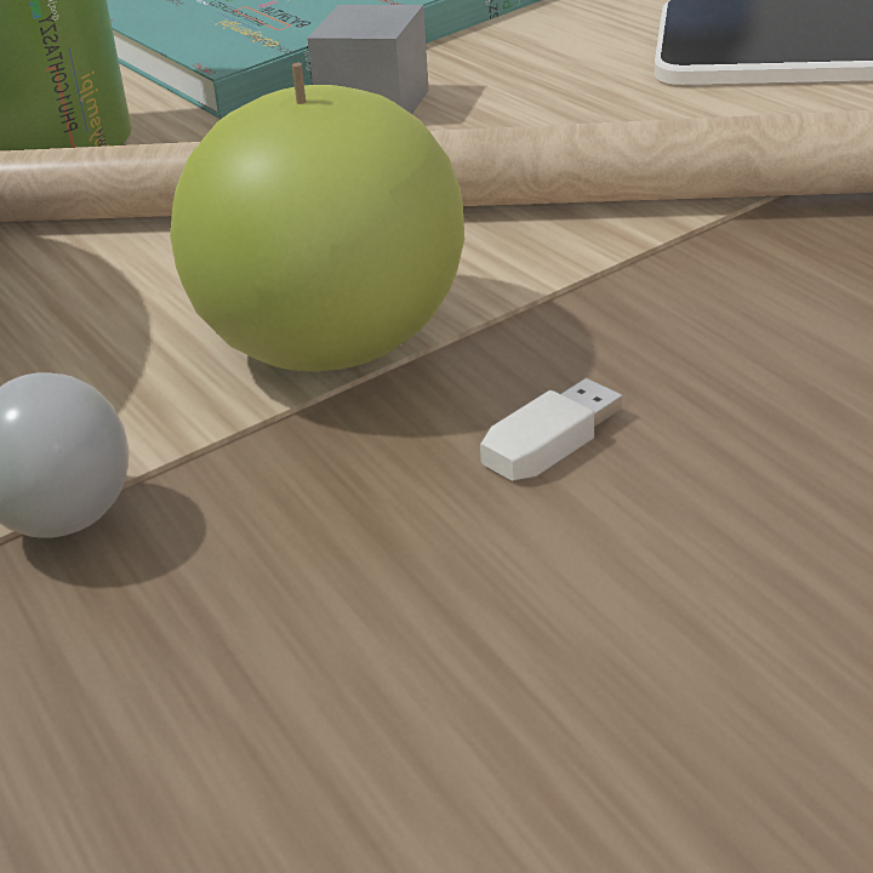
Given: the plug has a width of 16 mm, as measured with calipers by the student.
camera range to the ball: 319 mm
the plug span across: 16 mm
